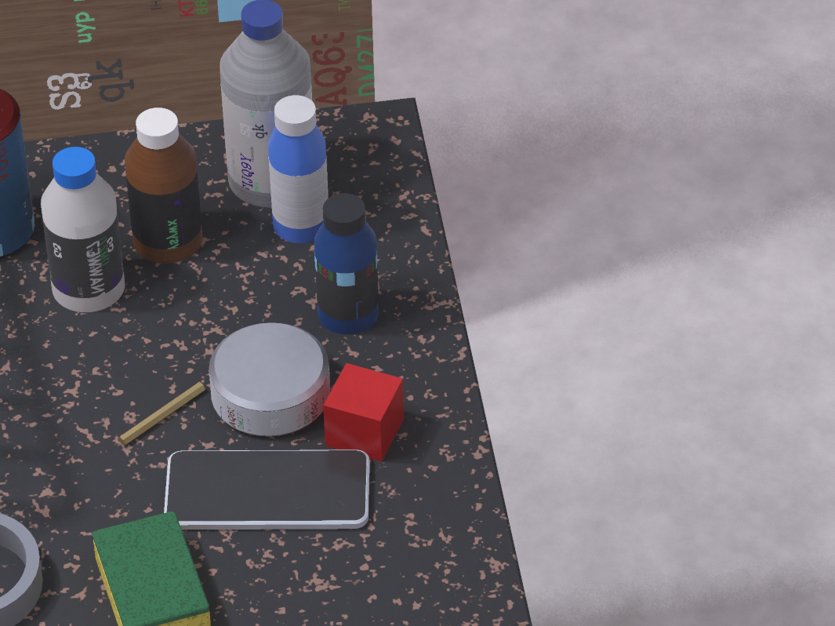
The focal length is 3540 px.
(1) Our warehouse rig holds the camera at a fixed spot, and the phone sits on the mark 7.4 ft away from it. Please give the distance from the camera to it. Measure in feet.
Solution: 7.4
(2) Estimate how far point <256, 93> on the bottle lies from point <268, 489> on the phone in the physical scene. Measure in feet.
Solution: 0.9
